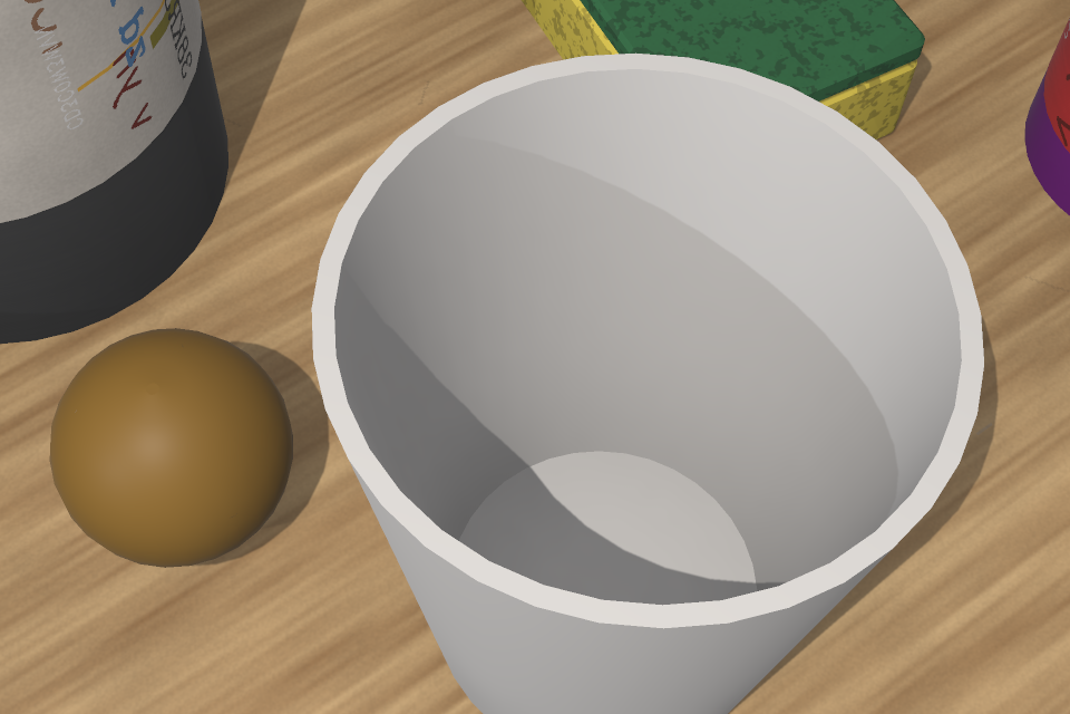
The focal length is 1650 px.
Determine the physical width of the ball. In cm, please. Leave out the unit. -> 4.1
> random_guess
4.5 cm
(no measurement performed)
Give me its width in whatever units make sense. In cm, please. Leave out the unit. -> 4.1
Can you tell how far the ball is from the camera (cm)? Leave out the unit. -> 27.5
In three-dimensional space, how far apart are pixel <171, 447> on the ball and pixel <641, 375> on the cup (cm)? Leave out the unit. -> 8.4
